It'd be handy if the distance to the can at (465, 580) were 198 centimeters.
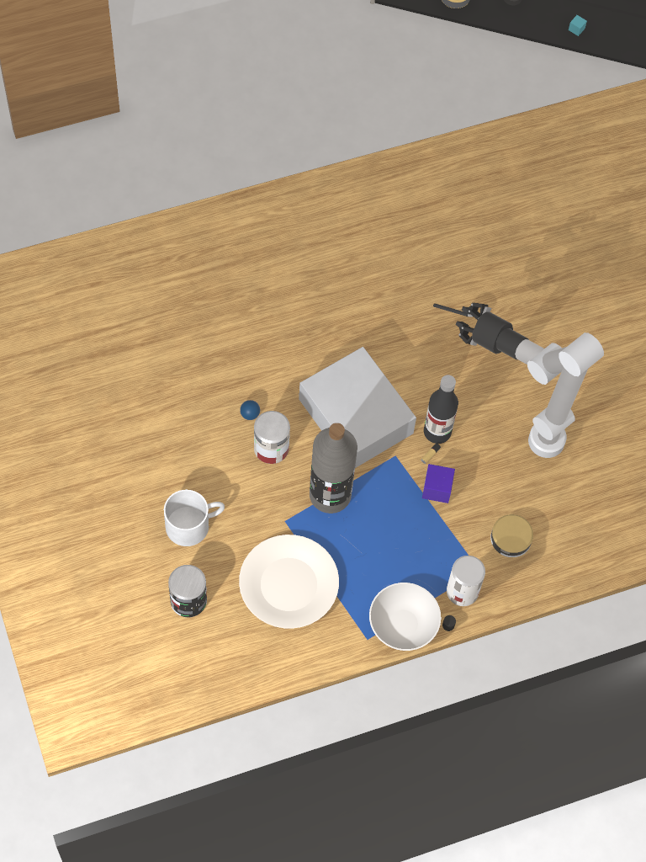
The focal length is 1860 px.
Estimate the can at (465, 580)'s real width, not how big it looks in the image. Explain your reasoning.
Depth: about 367.4 cm
Edges: (450, 575), (480, 585)
Size in pixels = sqrt((480 - 450)^2 + (585 - 575)^2) = 32 px
Real size = depth * size in pixels / focal length = 367.4 * 32 / 1860 = 6.3 cm
